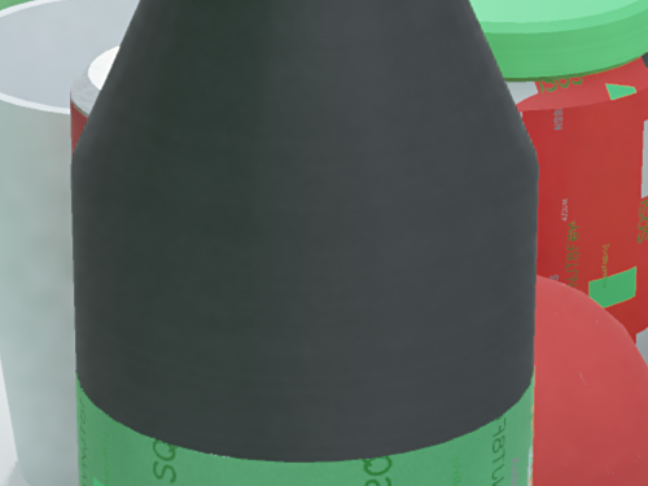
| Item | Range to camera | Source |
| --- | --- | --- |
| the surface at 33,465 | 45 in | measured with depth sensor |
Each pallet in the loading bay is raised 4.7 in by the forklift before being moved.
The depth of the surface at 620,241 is 45 in.
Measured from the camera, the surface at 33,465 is 45 in away.
